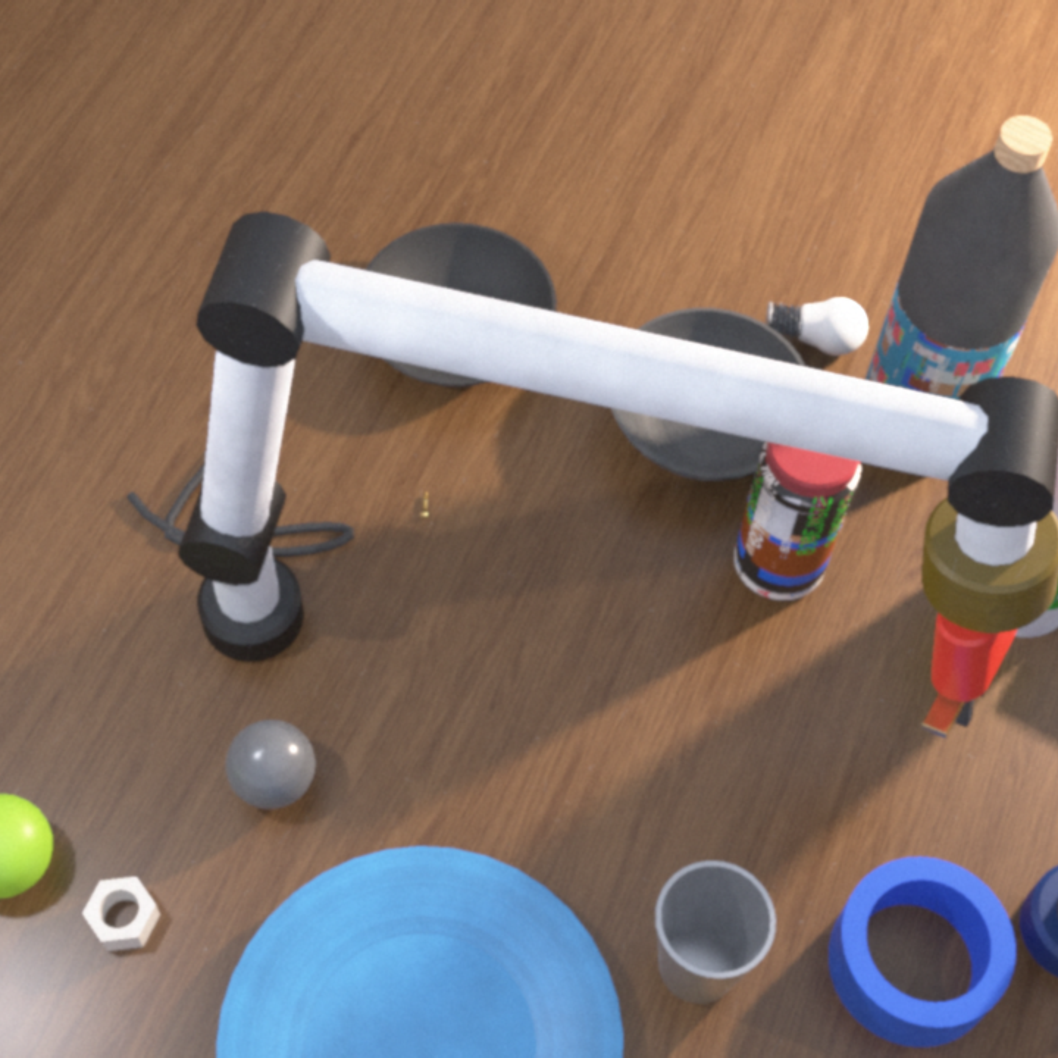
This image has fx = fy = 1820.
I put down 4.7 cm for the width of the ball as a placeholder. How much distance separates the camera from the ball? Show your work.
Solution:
Physical span: about 5.5 cm
Edge pixels: (225, 764), (313, 764)
Apparent span = 313 - 225 = 88 px
Distance from the camera = focal length * physical span / apparent span = 1820 * 5.5 / 88 = 113.8 cm
